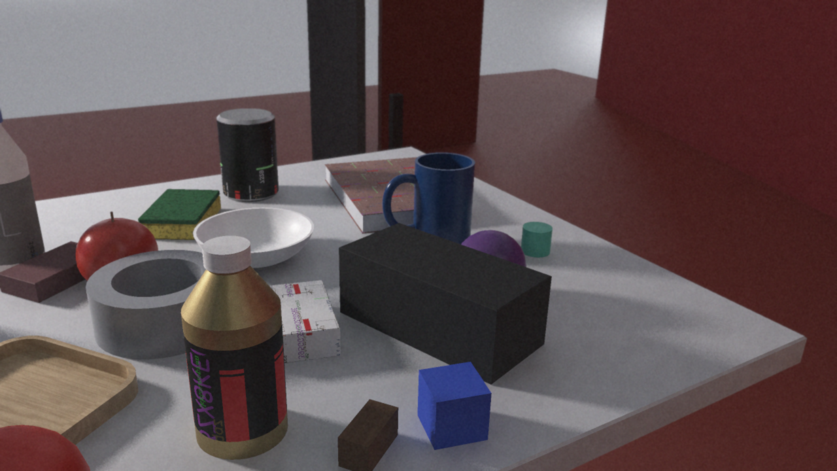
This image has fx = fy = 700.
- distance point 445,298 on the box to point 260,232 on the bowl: 32.2 centimetres
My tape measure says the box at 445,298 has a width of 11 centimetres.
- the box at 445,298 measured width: 11 centimetres
